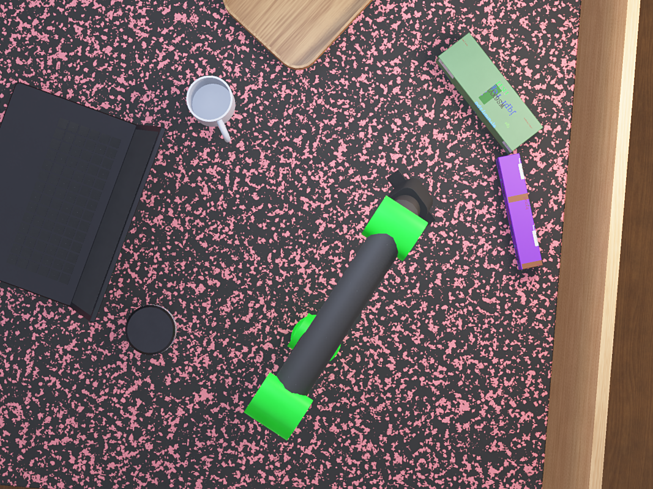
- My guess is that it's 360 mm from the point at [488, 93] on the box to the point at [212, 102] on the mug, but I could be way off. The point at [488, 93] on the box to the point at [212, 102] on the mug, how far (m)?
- about 0.47 meters
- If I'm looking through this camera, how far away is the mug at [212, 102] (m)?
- about 3 meters
